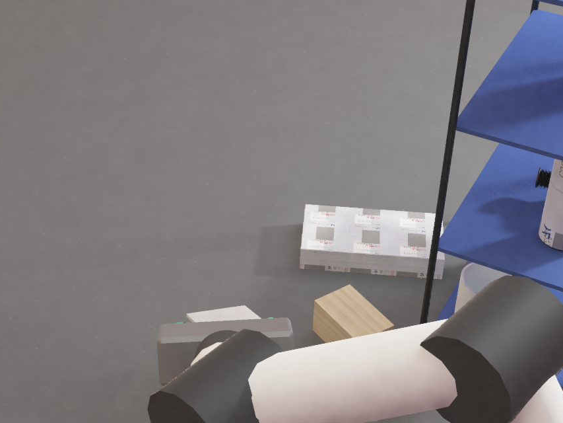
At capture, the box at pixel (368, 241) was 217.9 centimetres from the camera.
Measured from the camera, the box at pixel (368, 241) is 217.9 centimetres away.
